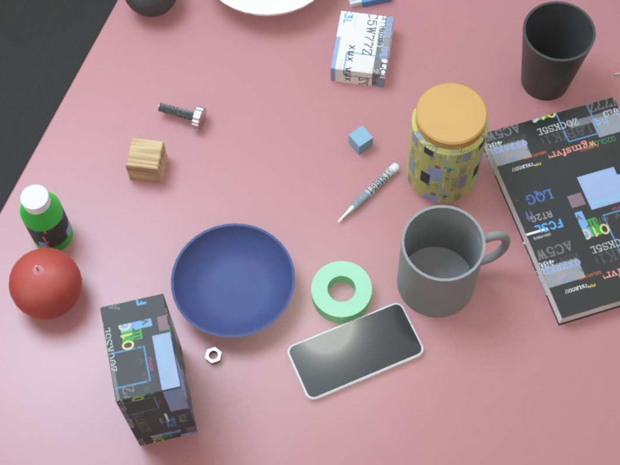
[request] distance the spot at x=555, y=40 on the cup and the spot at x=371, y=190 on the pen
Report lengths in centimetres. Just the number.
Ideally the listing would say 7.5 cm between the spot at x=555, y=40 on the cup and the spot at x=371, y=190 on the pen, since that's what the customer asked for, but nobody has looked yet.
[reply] 29.7
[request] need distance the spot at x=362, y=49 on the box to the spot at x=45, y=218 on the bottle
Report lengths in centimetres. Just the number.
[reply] 43.8
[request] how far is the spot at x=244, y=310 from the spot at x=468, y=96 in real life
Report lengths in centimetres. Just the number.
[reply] 34.4
